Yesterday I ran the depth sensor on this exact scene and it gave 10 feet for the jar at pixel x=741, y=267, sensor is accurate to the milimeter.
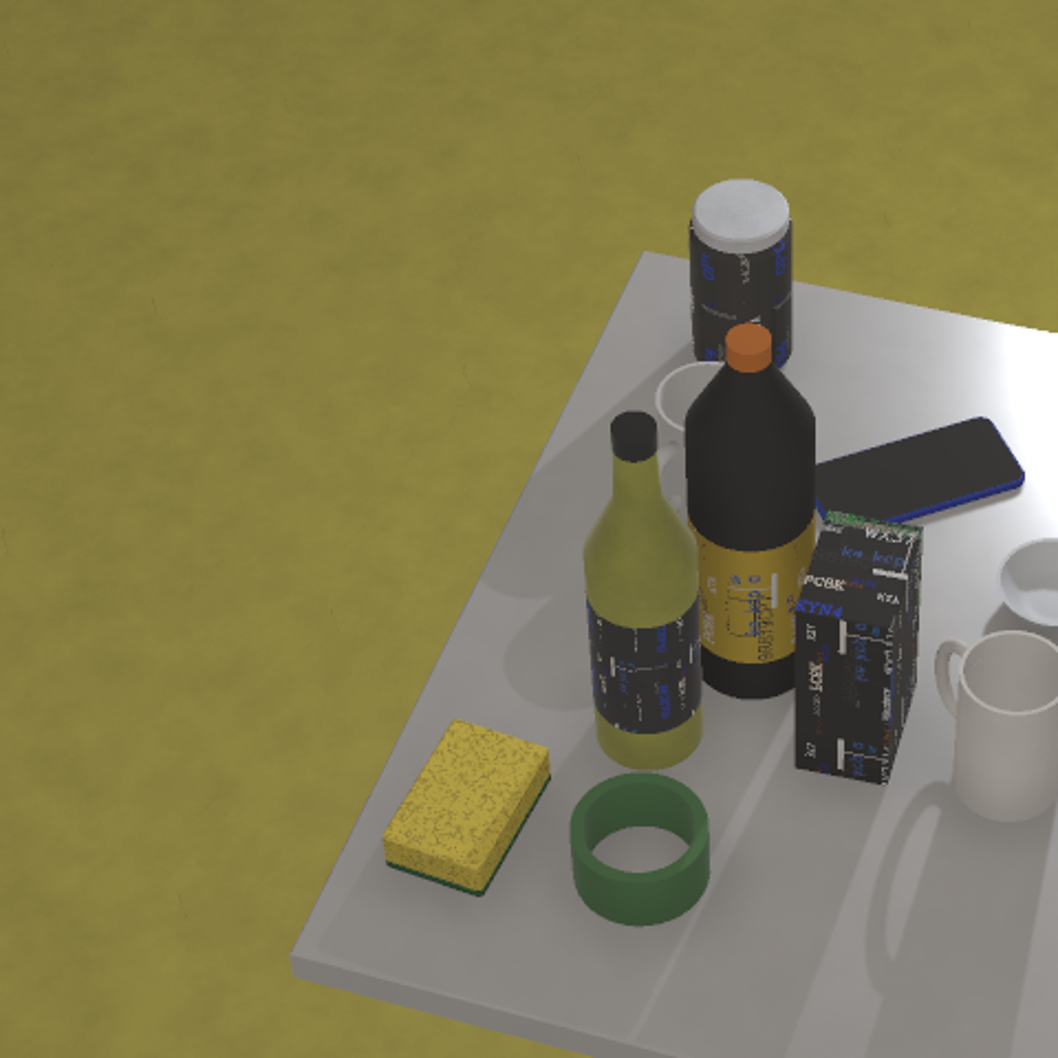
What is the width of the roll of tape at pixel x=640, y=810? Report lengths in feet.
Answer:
0.4 feet
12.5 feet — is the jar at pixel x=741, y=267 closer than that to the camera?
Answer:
yep
